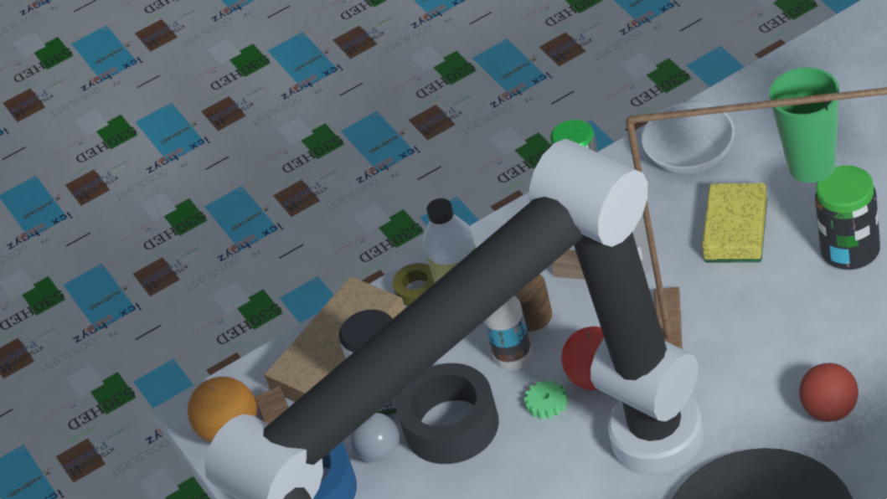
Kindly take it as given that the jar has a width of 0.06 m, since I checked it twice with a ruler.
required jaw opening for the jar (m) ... 0.06
